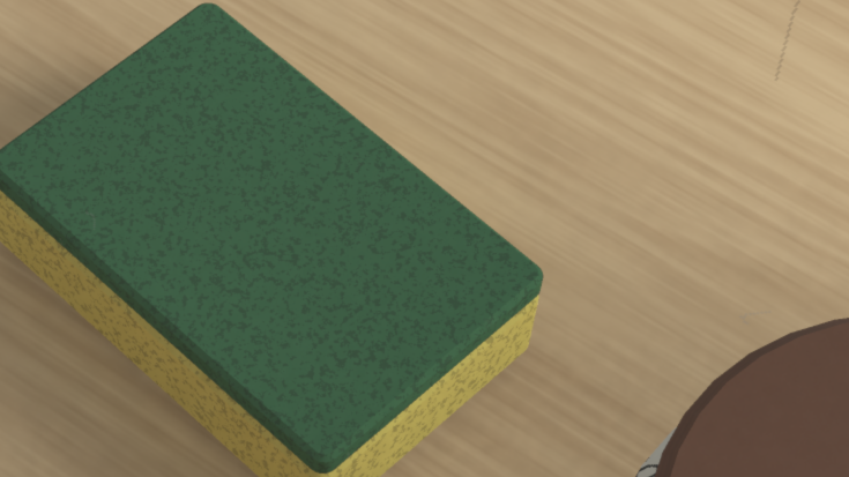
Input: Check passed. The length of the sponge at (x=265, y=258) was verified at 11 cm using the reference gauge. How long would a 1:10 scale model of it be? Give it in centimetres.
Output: 1.1
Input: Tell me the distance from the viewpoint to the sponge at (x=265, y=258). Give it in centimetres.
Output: 54
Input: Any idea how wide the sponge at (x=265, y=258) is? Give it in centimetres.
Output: 7.4
